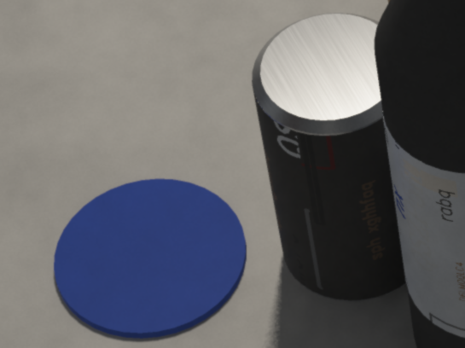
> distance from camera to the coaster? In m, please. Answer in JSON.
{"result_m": 1.47}
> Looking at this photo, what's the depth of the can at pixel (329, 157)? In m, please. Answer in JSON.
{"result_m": 1.37}
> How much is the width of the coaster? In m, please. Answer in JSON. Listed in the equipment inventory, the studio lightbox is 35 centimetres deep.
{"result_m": 0.08}
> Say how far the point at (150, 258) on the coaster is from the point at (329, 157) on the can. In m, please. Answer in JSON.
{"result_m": 0.14}
